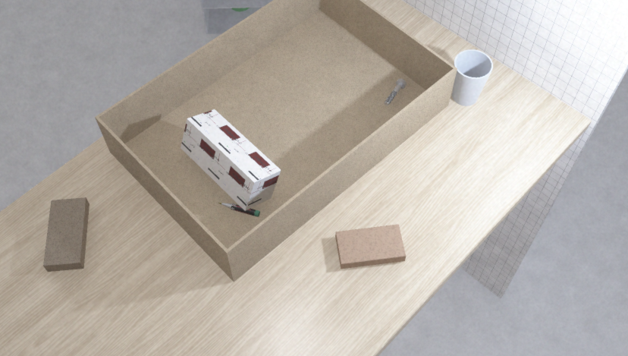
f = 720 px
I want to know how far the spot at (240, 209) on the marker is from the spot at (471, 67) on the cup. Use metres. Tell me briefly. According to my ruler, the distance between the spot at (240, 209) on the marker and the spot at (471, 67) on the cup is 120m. Roughly 0.58m. The 120m figure must have the wrong number or unit.
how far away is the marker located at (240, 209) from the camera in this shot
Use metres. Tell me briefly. Looks like 1.39m.
